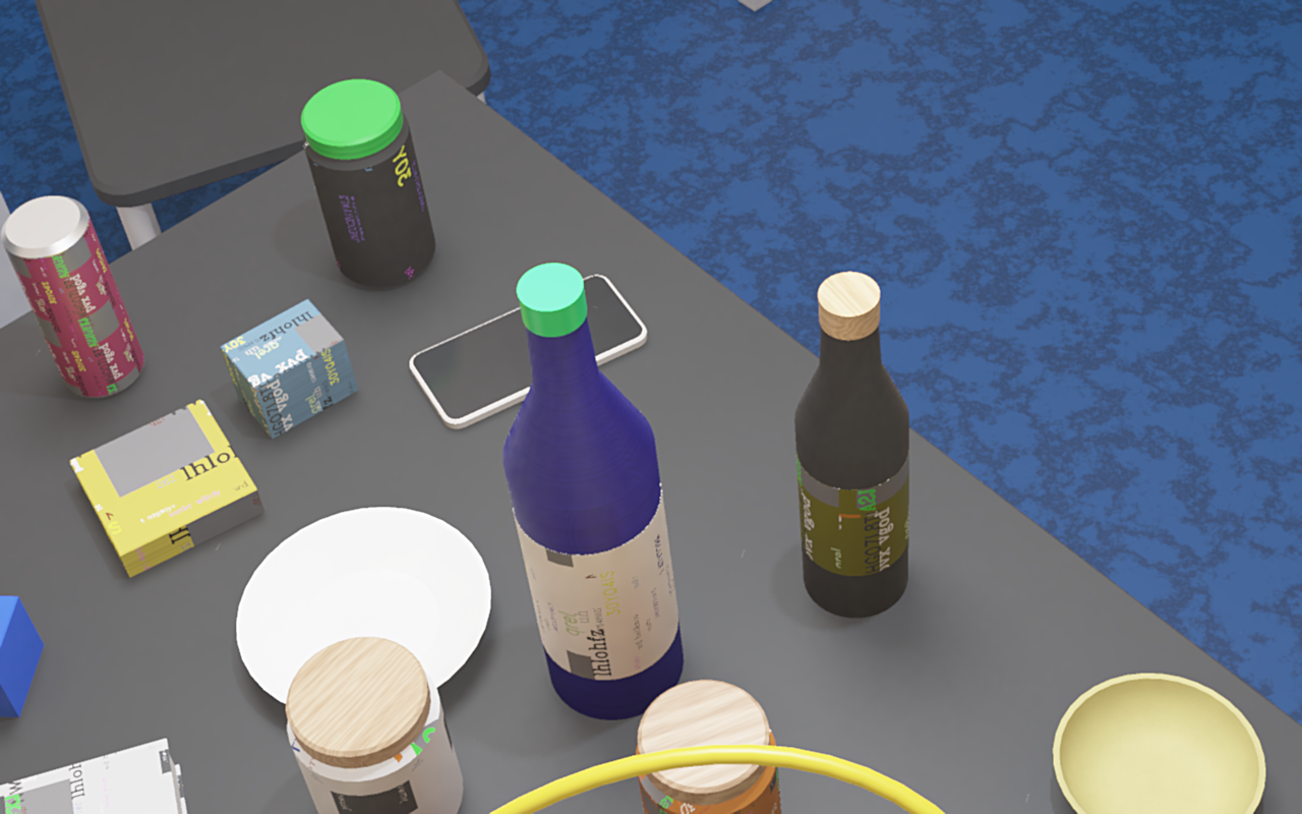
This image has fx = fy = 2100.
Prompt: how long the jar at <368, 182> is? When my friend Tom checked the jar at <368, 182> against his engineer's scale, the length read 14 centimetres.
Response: 14 centimetres

